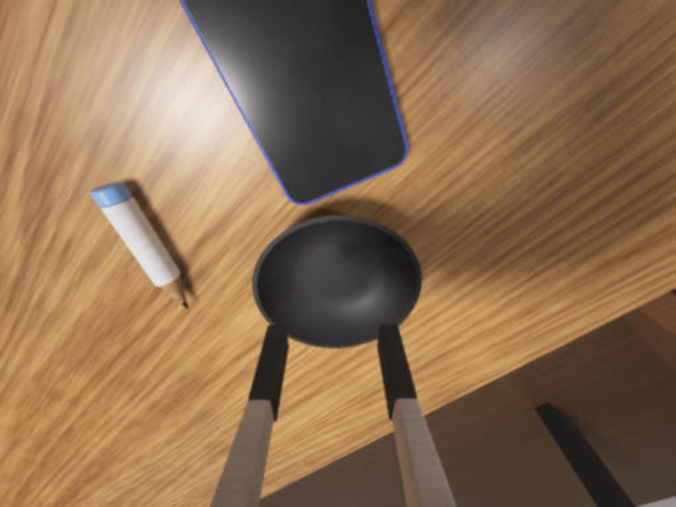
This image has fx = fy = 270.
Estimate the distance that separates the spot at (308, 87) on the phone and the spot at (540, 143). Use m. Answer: Straight-line distance, the spot at (308, 87) on the phone to the spot at (540, 143): 0.132 m.
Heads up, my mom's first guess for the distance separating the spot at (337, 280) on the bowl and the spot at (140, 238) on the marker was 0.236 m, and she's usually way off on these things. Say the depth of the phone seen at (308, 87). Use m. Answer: The distance between the lens and the phone seen at (308, 87) is 0.13 m.
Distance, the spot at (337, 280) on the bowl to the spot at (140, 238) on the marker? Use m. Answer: Between the spot at (337, 280) on the bowl and the spot at (140, 238) on the marker, the distance is 0.124 m.
